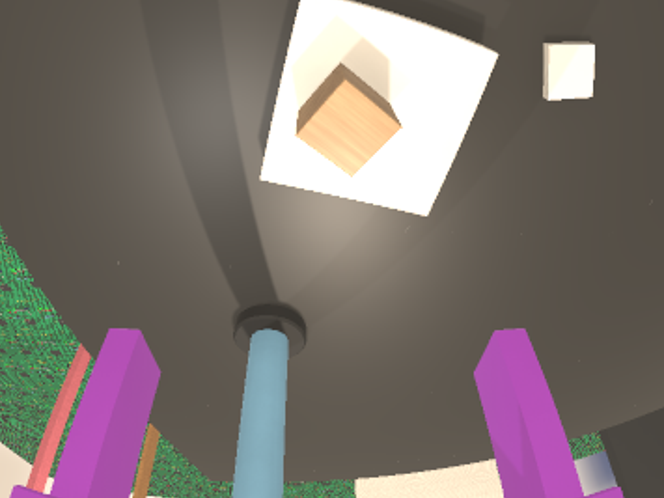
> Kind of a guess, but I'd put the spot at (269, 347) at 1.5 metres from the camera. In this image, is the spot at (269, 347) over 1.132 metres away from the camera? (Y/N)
N.
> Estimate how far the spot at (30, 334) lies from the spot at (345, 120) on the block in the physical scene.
Estimated: 2.537 metres.
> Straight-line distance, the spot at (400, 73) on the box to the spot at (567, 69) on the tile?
About 0.16 metres.
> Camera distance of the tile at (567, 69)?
The tile at (567, 69) sits about 0.284 metres away.
